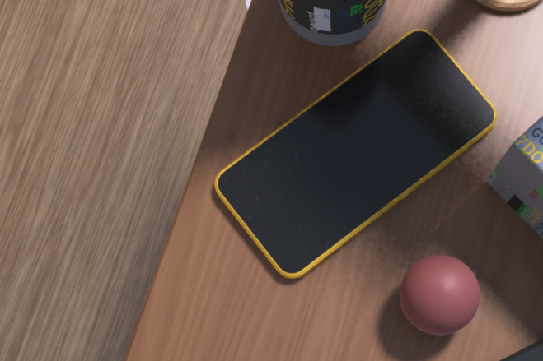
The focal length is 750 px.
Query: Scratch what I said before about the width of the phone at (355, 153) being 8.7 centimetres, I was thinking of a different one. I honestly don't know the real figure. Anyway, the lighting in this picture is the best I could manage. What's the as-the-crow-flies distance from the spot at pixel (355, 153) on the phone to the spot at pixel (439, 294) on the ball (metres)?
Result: 0.101 metres.
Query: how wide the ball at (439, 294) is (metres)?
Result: 0.041 metres.
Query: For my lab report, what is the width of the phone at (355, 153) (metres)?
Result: 0.076 metres.
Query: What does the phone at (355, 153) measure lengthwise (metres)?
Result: 0.156 metres.
